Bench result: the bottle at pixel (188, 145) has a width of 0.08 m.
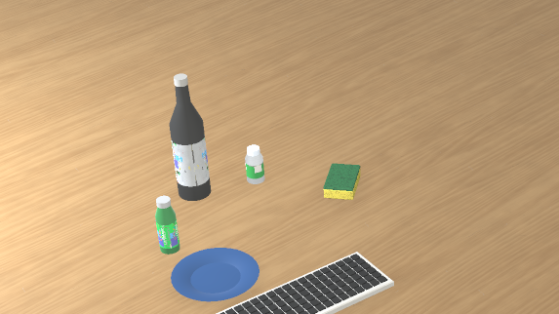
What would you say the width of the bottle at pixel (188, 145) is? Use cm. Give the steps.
True size ~ 8.0 cm (your figure)
So the width is 8.0 cm.
